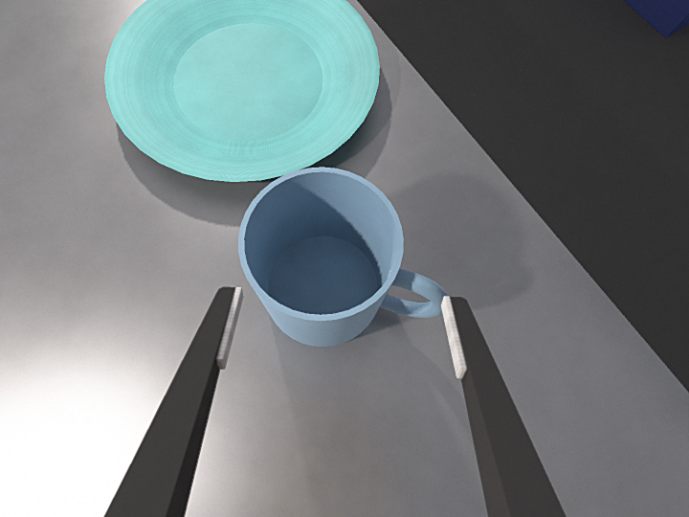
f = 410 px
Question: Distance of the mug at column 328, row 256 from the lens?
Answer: 31 cm

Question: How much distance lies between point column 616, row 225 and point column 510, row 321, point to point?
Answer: 113 cm

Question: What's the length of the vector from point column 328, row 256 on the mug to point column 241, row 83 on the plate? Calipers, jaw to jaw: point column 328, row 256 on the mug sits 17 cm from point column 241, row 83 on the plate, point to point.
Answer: 17 cm

